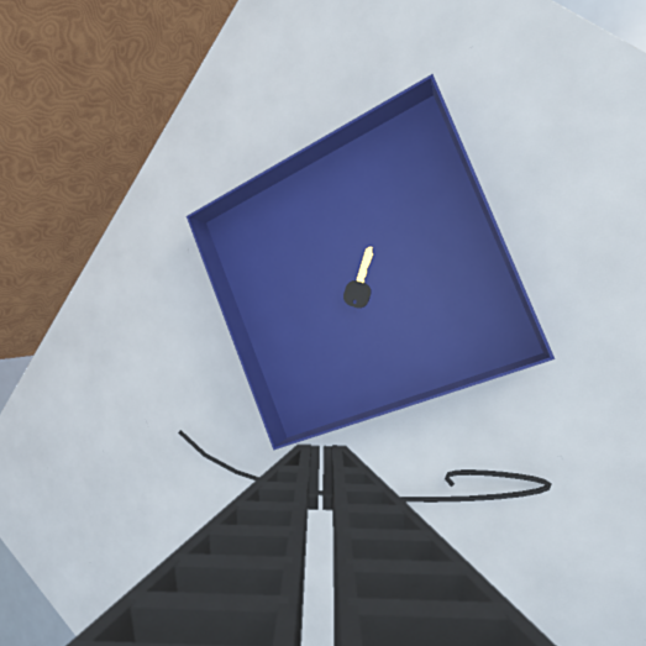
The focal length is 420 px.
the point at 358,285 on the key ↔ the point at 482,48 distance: 21.9 centimeters.
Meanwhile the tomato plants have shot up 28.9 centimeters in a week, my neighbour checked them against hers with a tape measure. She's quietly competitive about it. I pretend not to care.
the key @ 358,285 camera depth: 39.1 centimeters.
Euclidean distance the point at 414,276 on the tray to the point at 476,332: 7.2 centimeters.
